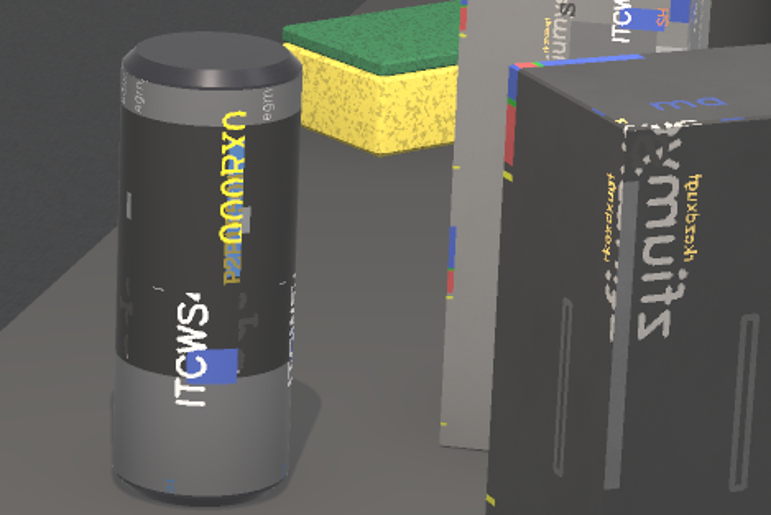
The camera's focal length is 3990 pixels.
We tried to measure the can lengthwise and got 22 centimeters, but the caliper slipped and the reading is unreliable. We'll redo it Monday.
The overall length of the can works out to 14 centimeters.
